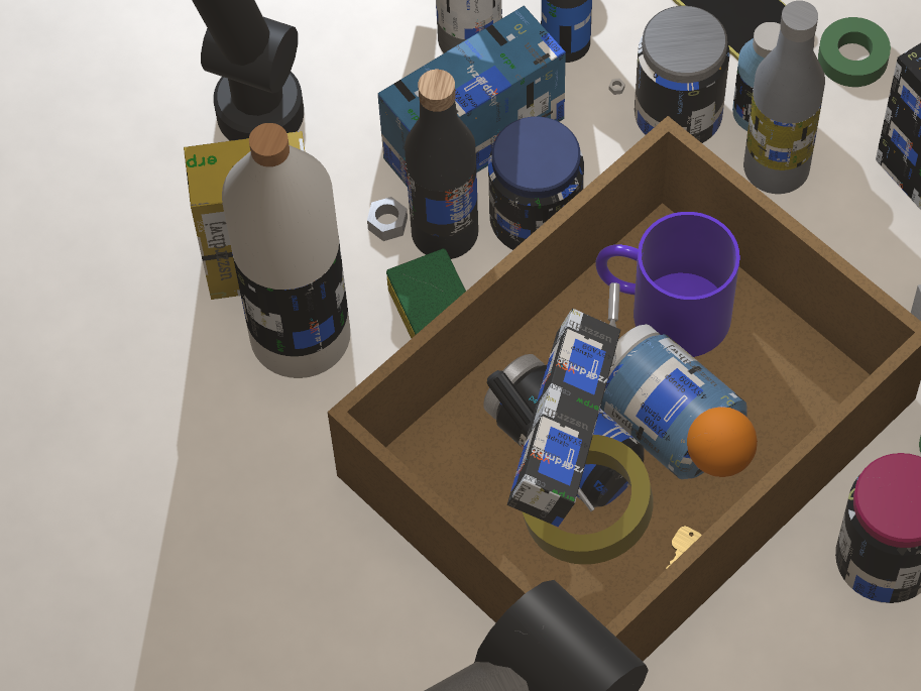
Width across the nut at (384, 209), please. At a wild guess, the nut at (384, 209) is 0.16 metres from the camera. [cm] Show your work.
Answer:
Depth: about 232.1 cm
Endpoints: (367, 218), (407, 218)
Span in the image = 407 - 367 = 40 px
Focal length: about 2630 px
True span = depth * span in the image / focal length = 232.1 * 40 / 2630 = 3.5 cm
